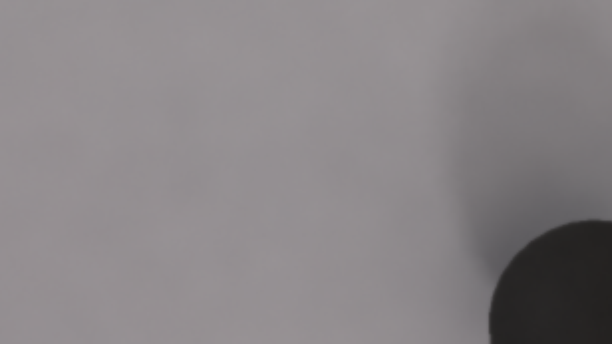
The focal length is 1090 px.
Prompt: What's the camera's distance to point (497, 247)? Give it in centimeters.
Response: 23.3

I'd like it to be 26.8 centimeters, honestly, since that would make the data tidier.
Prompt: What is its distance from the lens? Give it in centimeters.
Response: 23.3

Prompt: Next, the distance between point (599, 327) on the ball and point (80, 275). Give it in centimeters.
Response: 10.5

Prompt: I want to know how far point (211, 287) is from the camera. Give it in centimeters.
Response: 23

